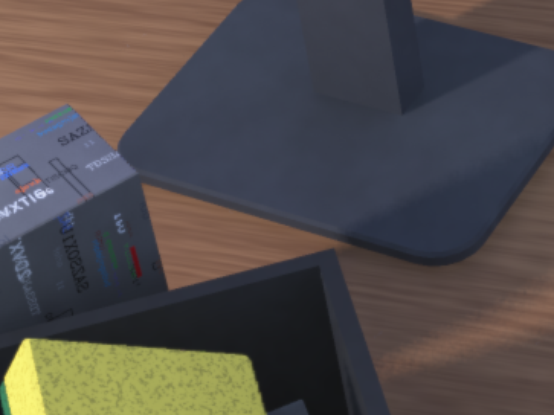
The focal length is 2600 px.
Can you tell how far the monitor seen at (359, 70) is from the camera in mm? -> Approx. 1381 mm
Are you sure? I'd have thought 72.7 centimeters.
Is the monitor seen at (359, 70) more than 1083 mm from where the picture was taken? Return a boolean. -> True
